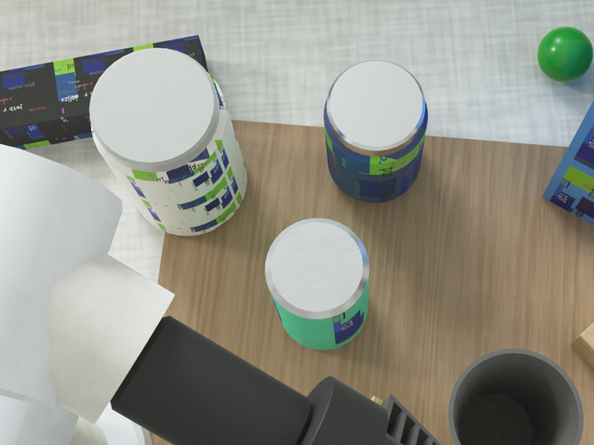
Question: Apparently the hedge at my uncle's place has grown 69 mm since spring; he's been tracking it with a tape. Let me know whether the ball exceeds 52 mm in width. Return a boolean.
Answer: False

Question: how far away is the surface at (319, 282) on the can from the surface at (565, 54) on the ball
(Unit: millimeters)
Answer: ~279 mm.

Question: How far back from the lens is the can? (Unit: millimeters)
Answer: ~651 mm.

